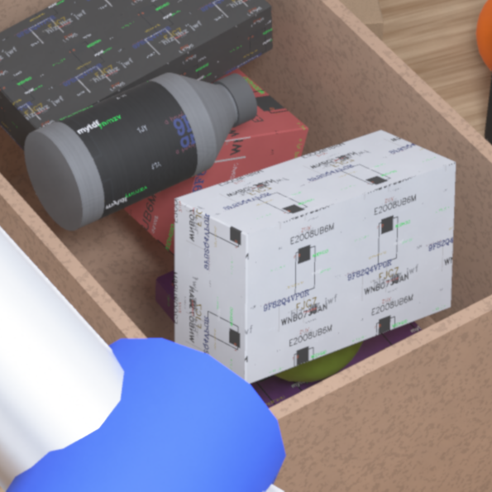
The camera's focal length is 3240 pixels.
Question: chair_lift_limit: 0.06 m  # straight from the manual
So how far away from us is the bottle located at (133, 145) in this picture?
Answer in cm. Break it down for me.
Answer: Physical size: about 14.3 cm
Edge pixels: (35, 189), (252, 91)
Apparent size = sqrt((252 - 35)^2 + (189 - 91)^2) = 238 px
Depth = focal length * physical size / apparent size = 3240 * 14.3 / 238 = 194.7 cm
